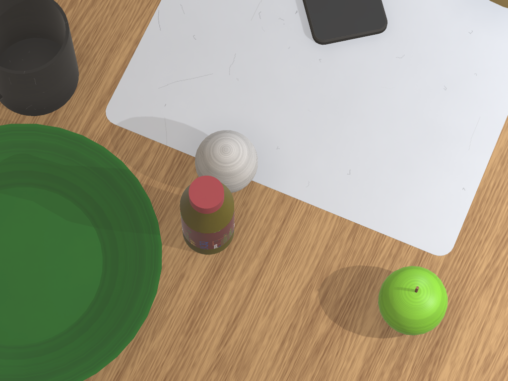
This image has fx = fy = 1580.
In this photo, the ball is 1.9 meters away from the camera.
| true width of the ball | 0.08 meters |
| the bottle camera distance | 1.84 meters |
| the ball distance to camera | 1.9 meters |
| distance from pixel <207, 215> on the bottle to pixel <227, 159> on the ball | 0.09 meters |
